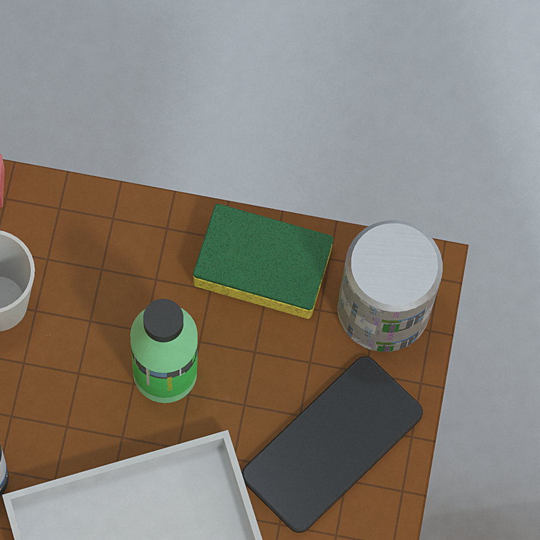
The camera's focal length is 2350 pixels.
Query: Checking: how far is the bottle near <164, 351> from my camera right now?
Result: 176 centimeters
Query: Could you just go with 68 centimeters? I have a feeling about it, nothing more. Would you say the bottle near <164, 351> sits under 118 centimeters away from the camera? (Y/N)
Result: N
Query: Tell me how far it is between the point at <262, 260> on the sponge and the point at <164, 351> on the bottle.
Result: 15 centimeters
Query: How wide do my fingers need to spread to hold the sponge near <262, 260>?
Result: 7 centimeters
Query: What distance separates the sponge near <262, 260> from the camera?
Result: 187 centimeters
